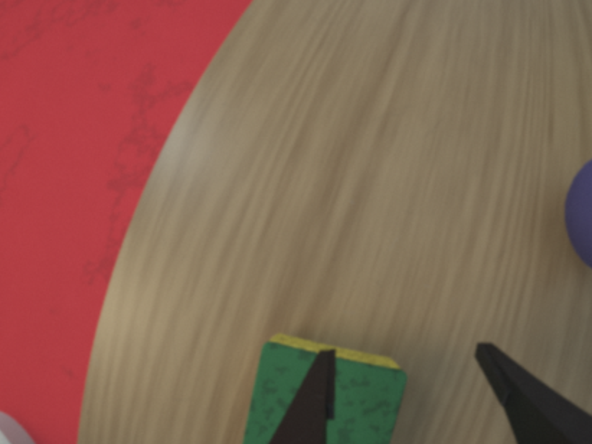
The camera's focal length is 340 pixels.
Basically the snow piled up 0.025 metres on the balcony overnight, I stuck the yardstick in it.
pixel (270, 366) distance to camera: 0.119 metres
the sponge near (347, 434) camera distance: 0.11 metres
